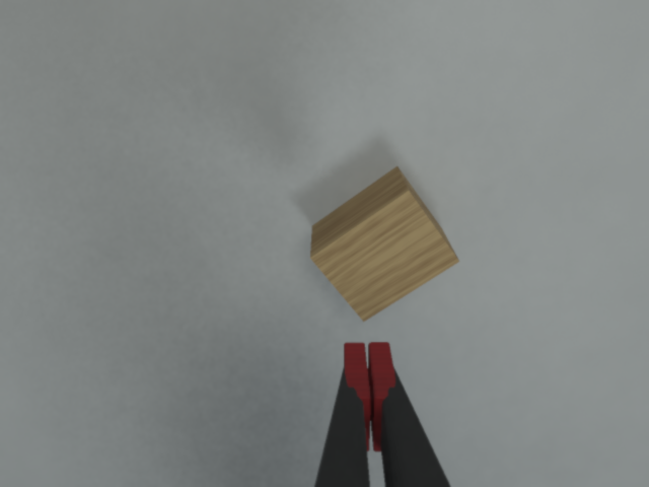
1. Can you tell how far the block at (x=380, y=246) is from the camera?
23.2 cm
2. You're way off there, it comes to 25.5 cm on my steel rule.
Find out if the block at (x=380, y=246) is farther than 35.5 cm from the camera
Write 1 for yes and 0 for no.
0
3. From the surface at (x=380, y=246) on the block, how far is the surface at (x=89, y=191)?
15.9 cm
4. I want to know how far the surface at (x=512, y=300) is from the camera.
31.5 cm
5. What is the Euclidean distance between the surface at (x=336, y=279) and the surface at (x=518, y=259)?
11.3 cm
